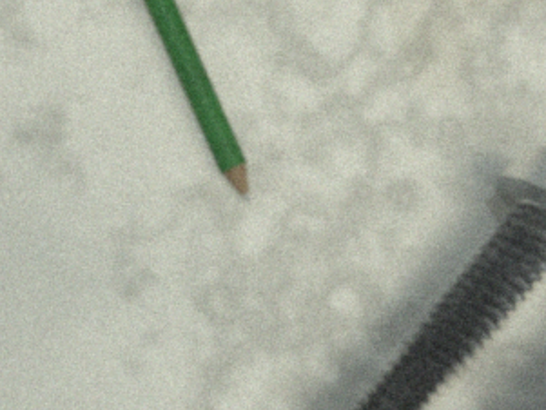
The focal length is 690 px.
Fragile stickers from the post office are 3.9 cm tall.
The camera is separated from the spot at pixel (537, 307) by 18.6 cm.
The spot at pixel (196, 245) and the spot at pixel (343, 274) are 3.9 cm apart.
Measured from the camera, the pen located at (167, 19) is 17.4 cm away.
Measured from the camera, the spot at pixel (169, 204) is 17.9 cm away.
